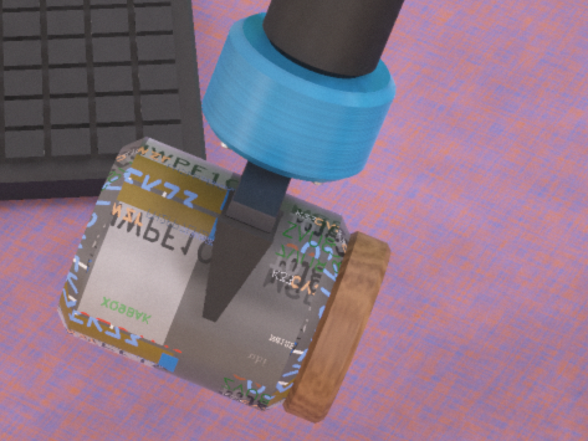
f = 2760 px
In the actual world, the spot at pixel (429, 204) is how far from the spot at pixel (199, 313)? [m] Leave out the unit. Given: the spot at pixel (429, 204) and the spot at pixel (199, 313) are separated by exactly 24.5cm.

0.245

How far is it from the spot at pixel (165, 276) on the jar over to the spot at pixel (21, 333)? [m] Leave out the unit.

0.184

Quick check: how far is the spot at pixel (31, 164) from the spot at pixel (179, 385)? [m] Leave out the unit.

0.126

